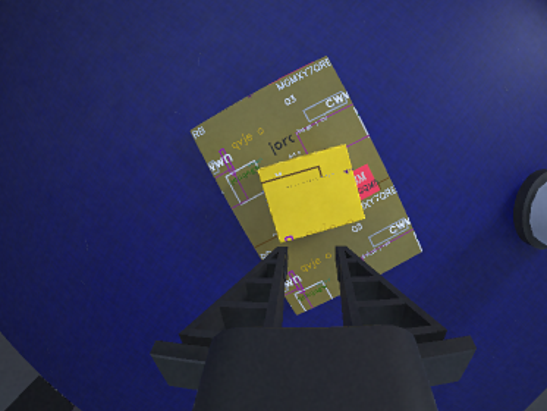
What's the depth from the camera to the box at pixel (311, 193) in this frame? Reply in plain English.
About 23.3 centimetres from the camera.
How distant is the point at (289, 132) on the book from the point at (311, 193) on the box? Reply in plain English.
Roughly 5.8 centimetres in a straight line.
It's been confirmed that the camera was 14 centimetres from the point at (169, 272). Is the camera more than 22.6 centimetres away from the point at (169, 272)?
no
